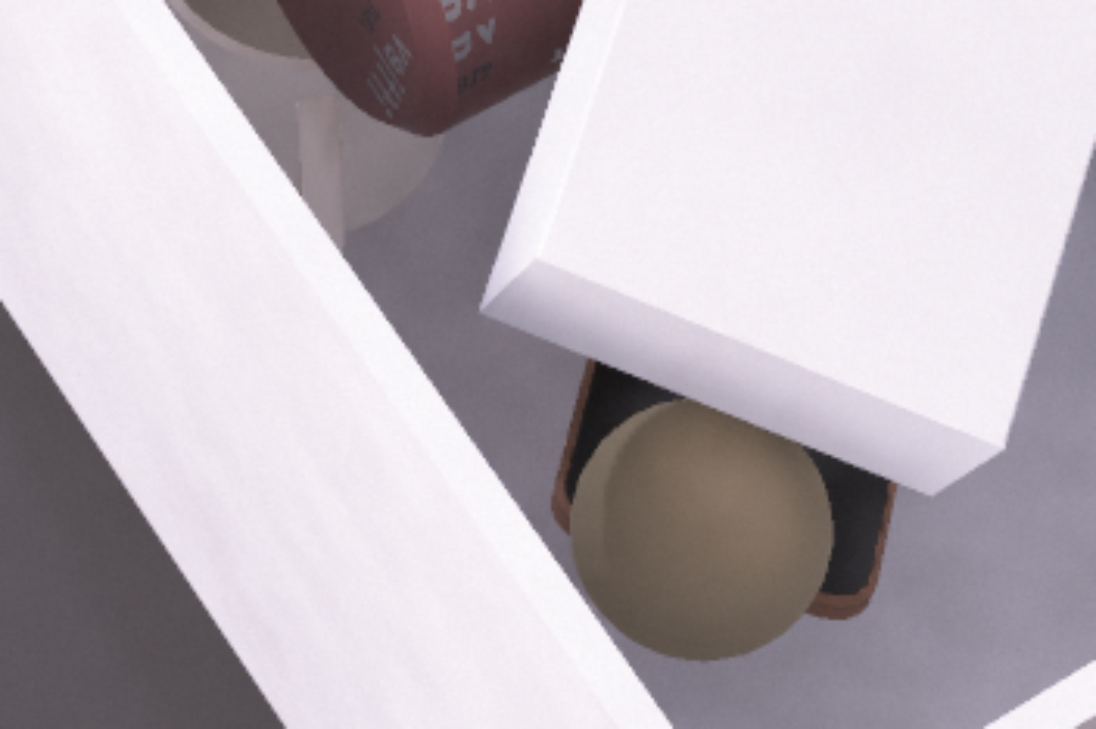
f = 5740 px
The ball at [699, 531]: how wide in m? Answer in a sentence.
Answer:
It's about 0.06 meters across.
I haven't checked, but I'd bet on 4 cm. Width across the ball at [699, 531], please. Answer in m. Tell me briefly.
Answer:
0.06 meters or so.
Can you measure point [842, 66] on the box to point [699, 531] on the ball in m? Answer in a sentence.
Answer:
I'd say 0.1 meters.
